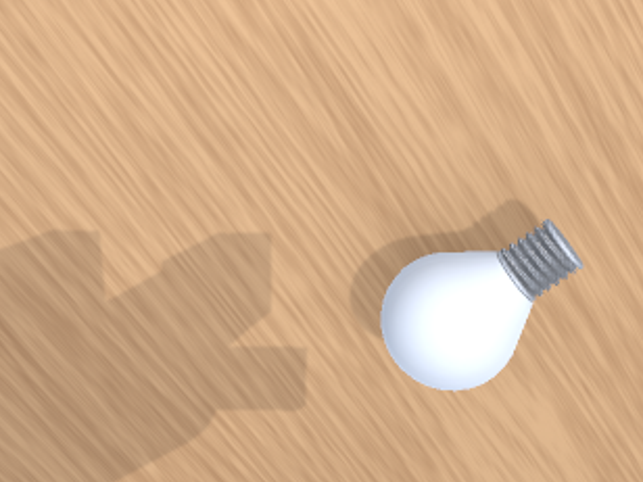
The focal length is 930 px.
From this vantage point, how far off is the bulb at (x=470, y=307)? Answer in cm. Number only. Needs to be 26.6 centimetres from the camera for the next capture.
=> 17.8
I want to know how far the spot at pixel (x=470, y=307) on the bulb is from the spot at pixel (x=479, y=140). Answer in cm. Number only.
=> 3.4
